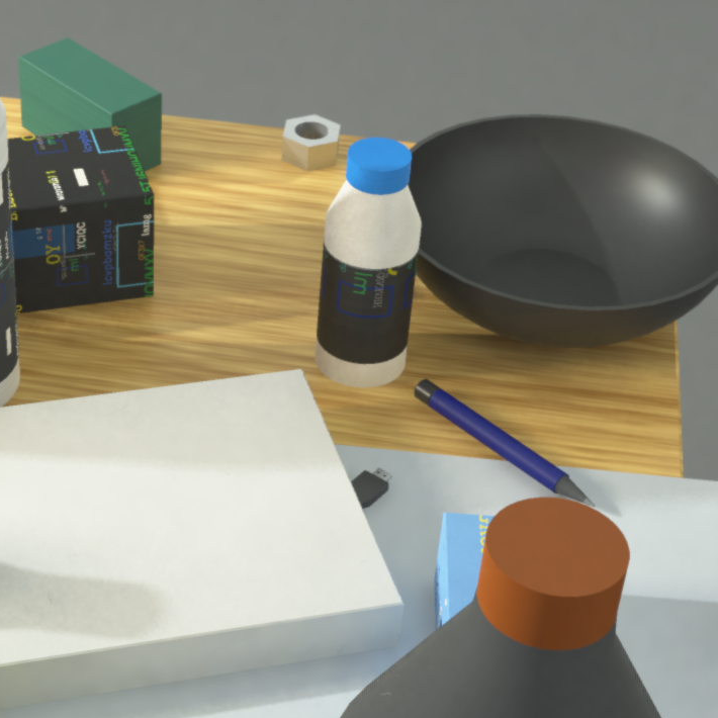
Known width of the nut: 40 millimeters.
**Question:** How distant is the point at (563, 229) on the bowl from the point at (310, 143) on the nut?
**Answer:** 195 millimeters

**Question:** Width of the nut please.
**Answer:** 40 millimeters

